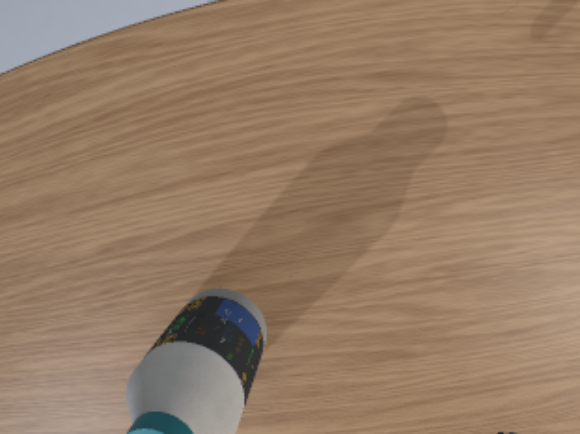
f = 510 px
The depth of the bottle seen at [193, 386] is 0.205 metres.
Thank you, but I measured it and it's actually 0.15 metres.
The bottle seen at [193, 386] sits 0.15 metres from the camera.
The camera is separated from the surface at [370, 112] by 0.202 metres.
